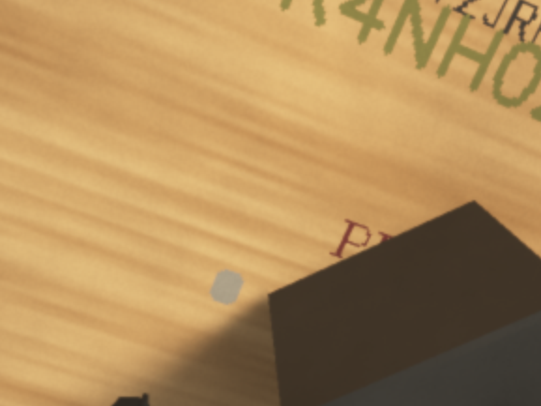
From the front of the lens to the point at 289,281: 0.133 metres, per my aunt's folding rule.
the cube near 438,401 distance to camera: 0.091 metres
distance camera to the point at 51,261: 0.129 metres
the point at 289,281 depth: 0.133 metres
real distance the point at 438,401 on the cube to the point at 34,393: 0.088 metres
